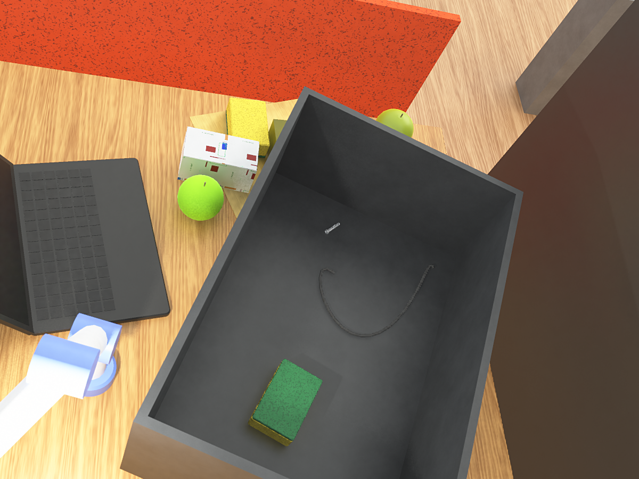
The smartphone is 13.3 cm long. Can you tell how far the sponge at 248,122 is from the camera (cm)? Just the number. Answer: 131
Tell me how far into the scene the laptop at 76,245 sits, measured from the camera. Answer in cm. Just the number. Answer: 111.2
